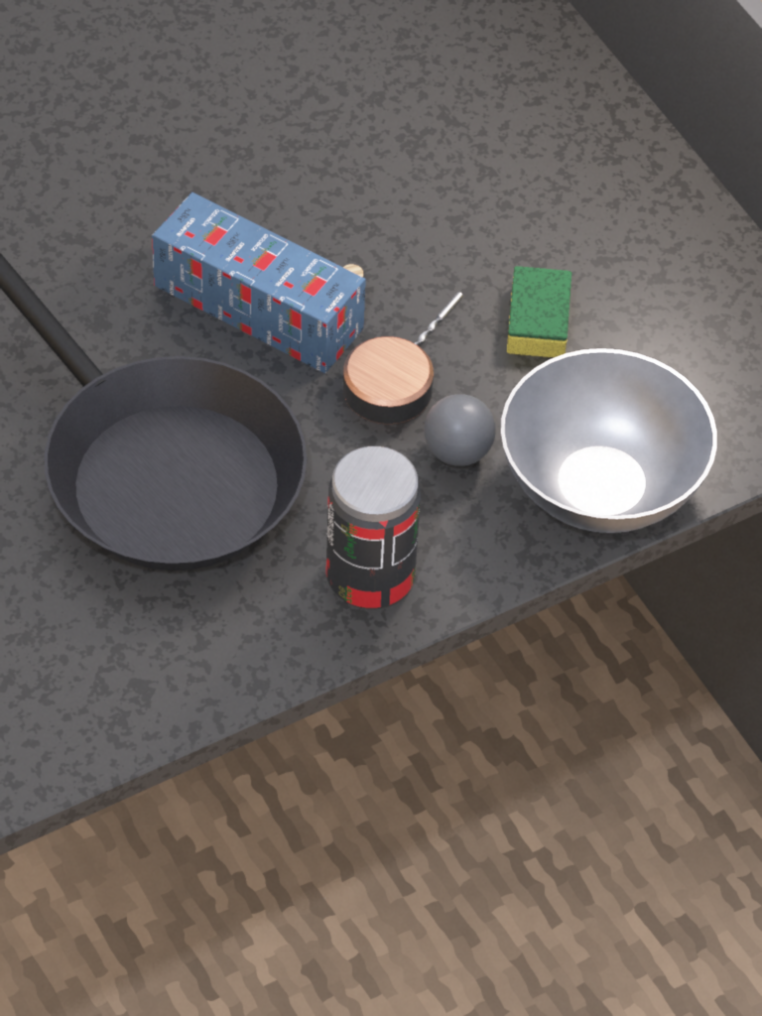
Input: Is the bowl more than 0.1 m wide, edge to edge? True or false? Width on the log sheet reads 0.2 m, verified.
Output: True
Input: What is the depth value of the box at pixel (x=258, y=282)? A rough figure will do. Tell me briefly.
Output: The depth is 3 m.
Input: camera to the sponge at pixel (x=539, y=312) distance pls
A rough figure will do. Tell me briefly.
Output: That's 3 m.
